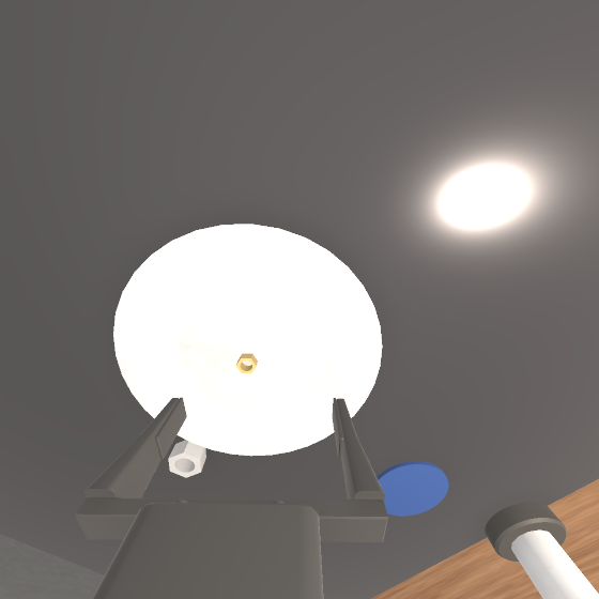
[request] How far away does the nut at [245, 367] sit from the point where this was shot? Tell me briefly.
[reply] 0.227m or so.
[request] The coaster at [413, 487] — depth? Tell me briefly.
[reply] I'd say 0.294m.
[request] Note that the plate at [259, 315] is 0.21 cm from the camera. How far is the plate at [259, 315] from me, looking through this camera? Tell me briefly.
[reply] It looks closer to 0.213m, so I'd double-check that 0.21 cm.
